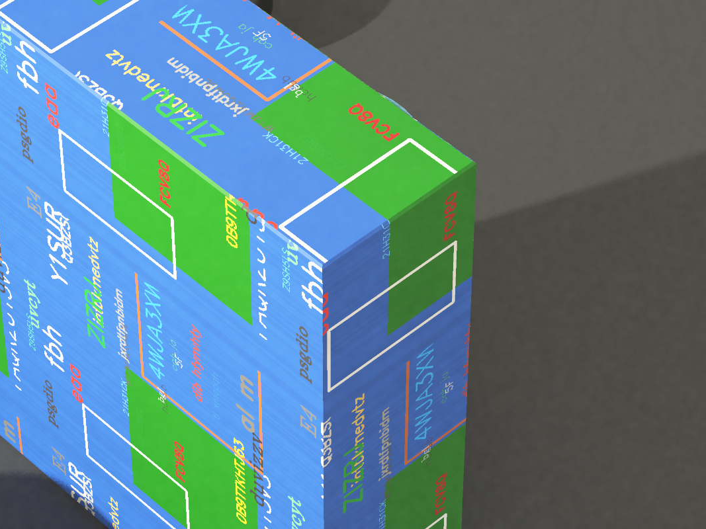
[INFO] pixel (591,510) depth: 109 cm.
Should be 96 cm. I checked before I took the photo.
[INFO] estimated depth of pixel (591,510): 96 cm.
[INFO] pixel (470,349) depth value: 100 cm.
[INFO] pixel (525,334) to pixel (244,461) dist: 17 cm.
